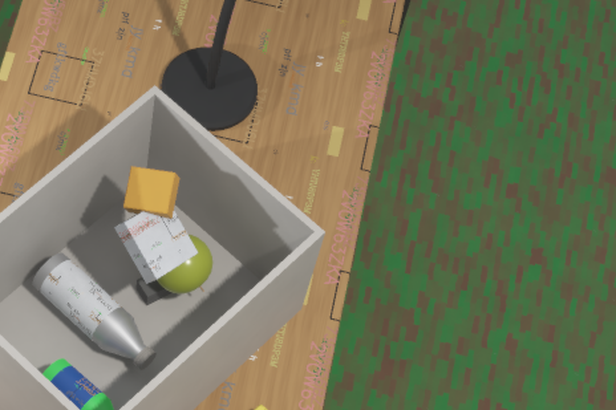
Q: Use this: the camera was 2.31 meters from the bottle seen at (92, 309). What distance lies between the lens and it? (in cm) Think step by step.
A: Distance from the camera ≈ 231.0 cm (from the question)
No estimate is needed, so the answer is 231.0 cm.
